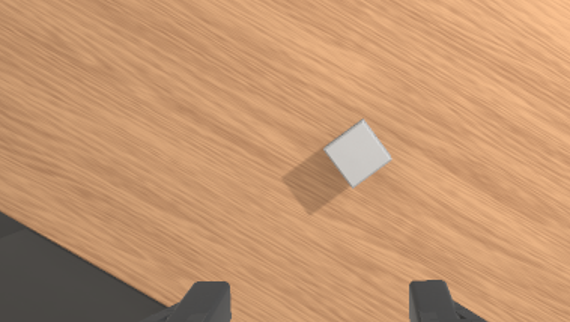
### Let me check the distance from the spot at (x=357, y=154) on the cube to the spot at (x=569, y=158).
15.3 centimeters

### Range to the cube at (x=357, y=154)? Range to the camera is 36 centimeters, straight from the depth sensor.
36 centimeters

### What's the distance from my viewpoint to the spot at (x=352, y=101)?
38.9 centimeters

